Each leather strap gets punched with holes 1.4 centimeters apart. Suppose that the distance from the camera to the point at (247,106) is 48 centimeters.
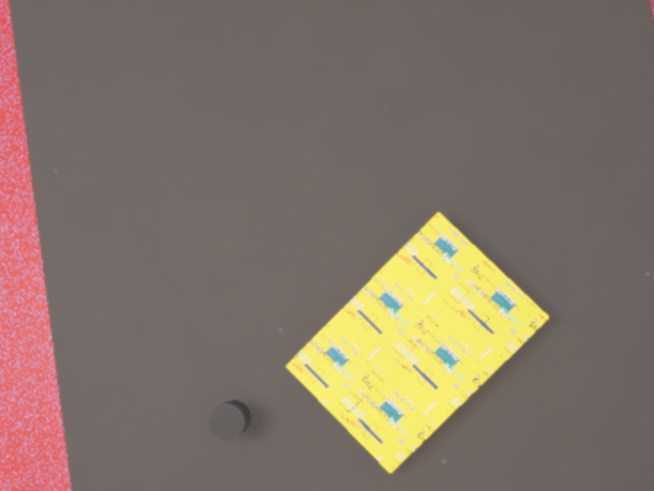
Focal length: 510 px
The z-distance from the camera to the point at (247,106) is 48 centimeters.
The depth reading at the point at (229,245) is 46.3 centimeters.
